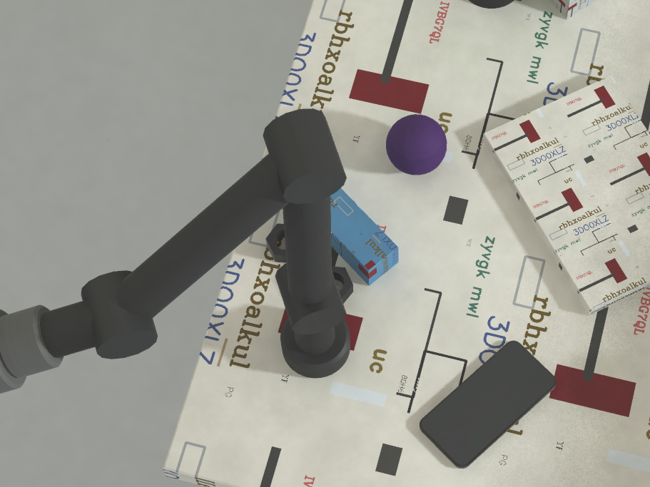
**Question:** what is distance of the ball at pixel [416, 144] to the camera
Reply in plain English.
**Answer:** The ball at pixel [416, 144] has a depth from the camera of 199 cm.

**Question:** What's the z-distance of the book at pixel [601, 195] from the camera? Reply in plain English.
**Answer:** Along the camera's viewing axis, the book at pixel [601, 195] is 201 cm out.

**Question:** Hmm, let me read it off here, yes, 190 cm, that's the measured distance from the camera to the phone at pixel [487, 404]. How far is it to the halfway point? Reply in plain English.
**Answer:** That comes to 95 cm.

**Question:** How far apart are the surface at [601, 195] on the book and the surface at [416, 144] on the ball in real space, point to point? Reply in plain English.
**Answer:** Measured in 3D, the distance from the surface at [601, 195] on the book to the surface at [416, 144] on the ball is 21 cm.

